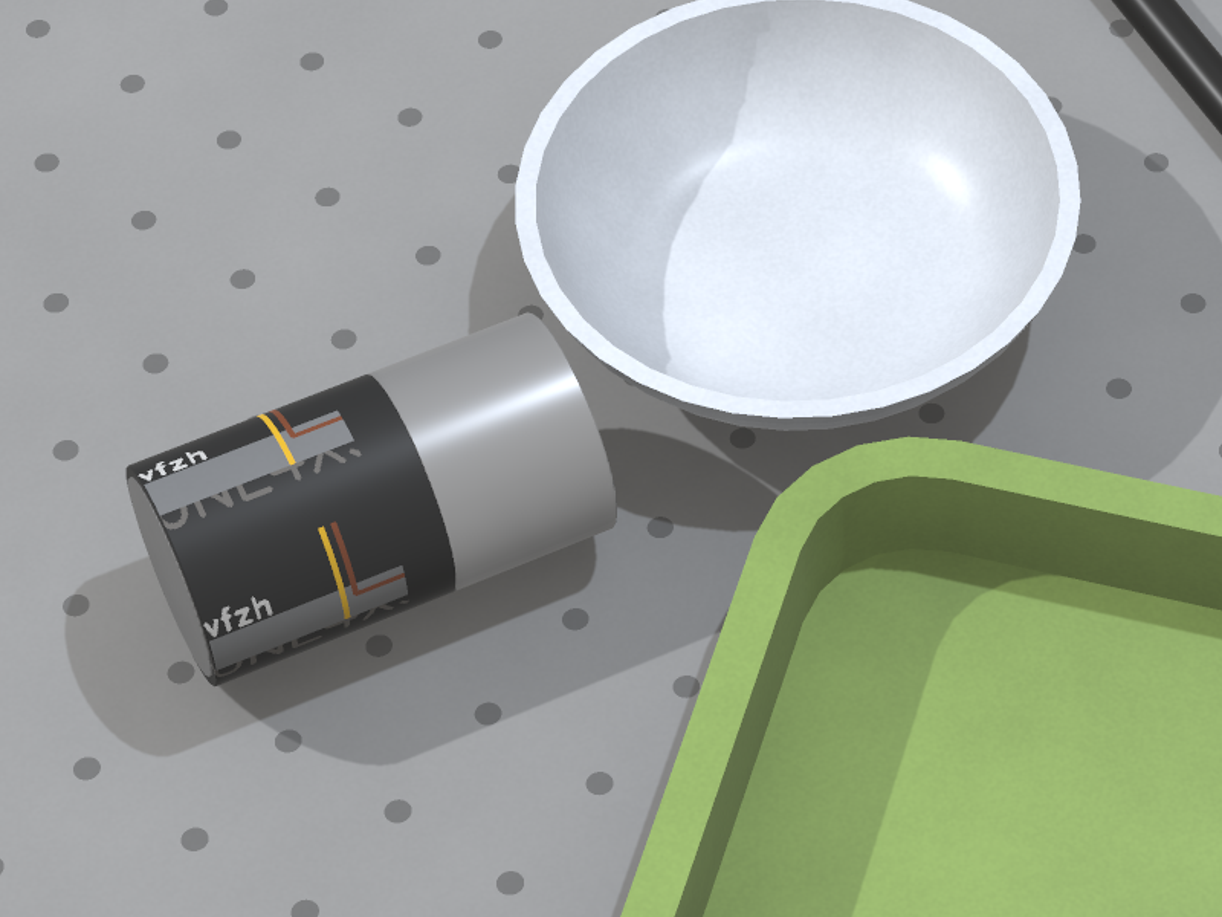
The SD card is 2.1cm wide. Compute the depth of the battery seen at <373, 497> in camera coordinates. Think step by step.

True size ≈ 3.2 cm
Edge pixels: (331, 387), (418, 605)
Apparent size = √((418 - 331)² + (605 - 387)²) = 235 px
Focal length ≈ 4400 px
Distance = focal length · true size / apparent size = 4400 · 3.2 / 235 = 59.9 cm
